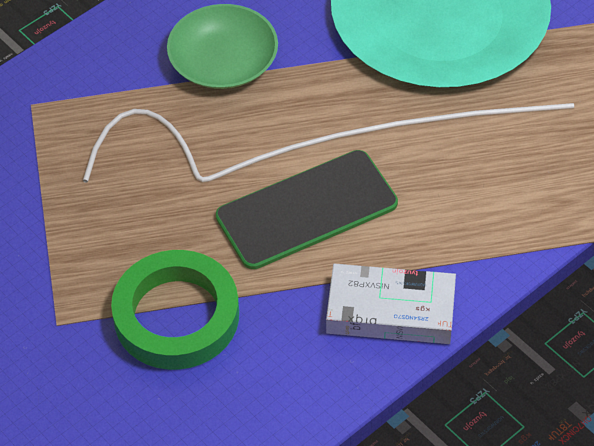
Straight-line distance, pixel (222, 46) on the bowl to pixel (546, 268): 0.41 m.
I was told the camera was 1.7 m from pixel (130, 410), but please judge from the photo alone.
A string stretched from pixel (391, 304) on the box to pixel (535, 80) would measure 0.32 m.
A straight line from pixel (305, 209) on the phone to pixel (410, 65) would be 0.2 m long.
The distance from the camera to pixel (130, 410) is 1.59 m.
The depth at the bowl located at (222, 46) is 1.83 m.
